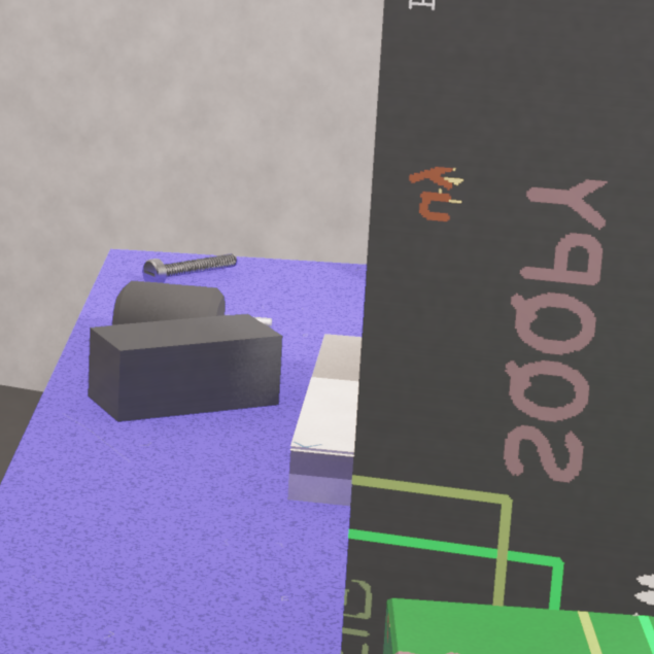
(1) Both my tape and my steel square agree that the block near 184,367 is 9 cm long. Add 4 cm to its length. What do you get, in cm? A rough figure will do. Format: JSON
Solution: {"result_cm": 13}
